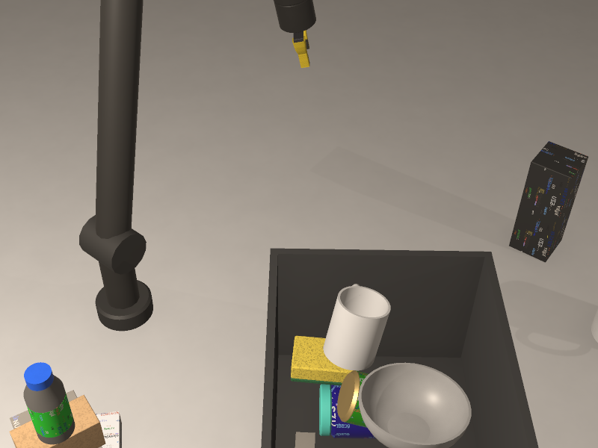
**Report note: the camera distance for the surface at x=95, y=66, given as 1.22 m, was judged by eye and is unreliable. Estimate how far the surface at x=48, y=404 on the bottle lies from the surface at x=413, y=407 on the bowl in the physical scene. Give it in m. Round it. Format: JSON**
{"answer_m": 0.44}

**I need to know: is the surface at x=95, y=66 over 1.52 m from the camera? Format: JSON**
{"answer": true}

